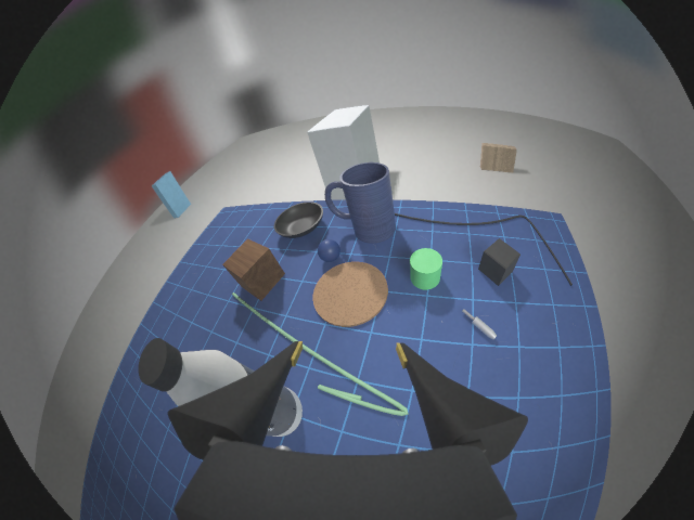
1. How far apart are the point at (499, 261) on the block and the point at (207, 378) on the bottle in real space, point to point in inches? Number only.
11.6
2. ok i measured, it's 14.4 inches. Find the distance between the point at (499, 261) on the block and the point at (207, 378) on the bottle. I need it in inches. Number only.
14.4
